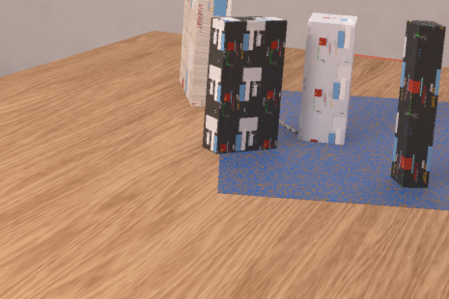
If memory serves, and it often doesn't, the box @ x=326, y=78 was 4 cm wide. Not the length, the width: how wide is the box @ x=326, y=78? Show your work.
Depth ≈ 144.7 cm
Edges: (303, 76), (351, 80)
Size in the image = √((351 − 303)² + (80 − 76)²) = 48 px
Focal length ≈ 1040 px
Actual size = depth × size in the image / focal length = 144.7 × 48 / 1040 = 6.7 cm
